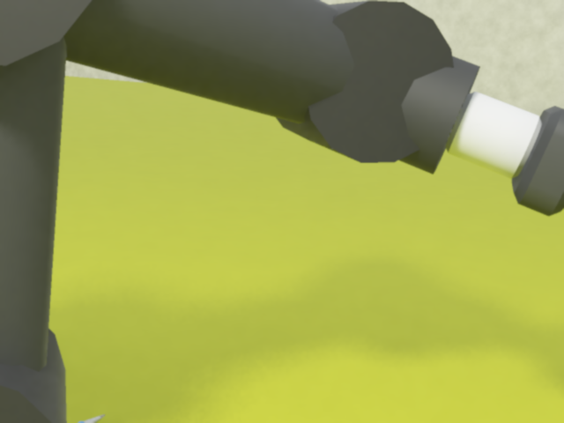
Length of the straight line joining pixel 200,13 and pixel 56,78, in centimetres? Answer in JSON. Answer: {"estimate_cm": 7.3}
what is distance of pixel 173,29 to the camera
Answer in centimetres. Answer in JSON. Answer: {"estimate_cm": 34}
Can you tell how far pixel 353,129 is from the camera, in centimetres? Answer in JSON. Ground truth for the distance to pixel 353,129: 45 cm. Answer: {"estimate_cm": 45}
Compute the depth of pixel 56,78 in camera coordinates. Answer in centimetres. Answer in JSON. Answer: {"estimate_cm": 32.4}
